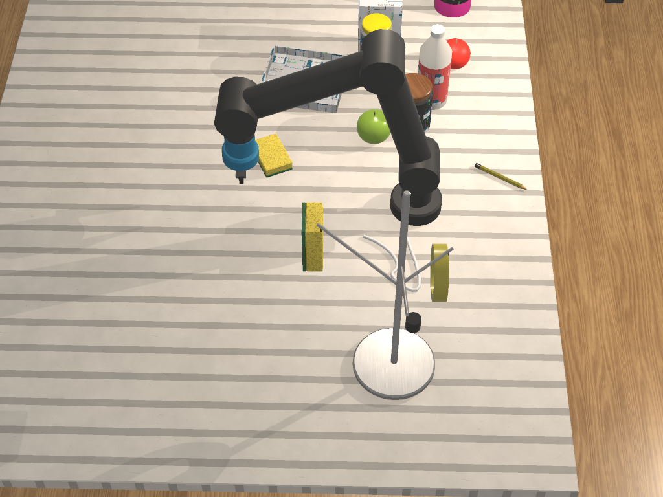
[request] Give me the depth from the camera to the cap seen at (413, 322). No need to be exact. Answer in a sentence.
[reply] The z-distance from the camera to the cap seen at (413, 322) is 181 centimeters.
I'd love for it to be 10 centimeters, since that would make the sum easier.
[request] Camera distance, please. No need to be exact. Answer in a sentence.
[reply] The z-distance from the camera to the cap seen at (413, 322) is 181 centimeters.
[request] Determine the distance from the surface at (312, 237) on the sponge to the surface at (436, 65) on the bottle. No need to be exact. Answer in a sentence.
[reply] Going straight from the surface at (312, 237) on the sponge to the surface at (436, 65) on the bottle covers 67 centimeters.
